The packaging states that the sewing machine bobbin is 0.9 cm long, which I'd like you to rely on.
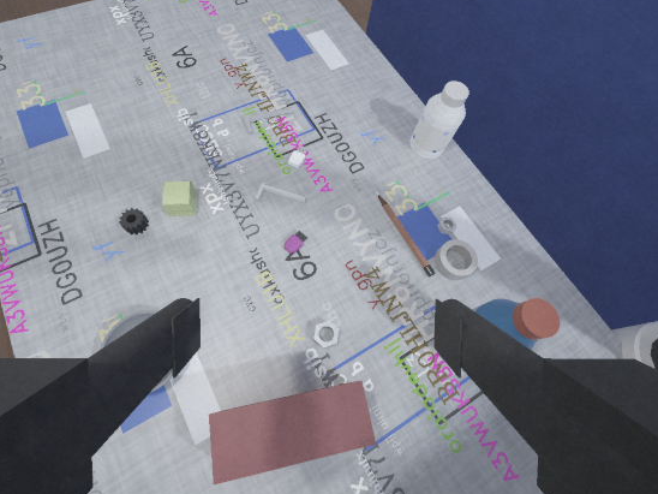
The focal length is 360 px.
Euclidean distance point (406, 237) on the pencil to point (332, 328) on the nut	15 cm
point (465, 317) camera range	14.7 cm
